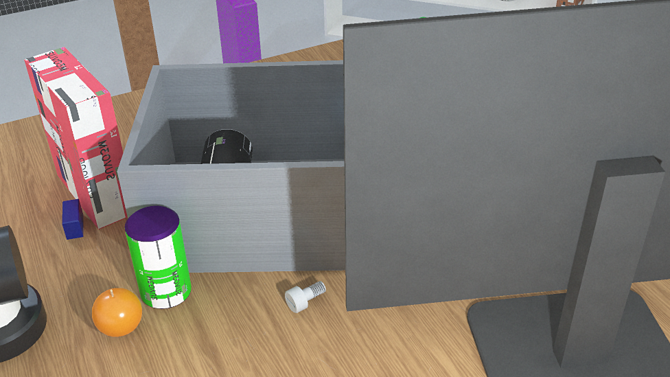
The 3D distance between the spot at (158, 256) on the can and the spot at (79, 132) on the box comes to 21.6 centimeters.
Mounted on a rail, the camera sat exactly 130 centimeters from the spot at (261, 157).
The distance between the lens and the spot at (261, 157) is 130 centimeters.
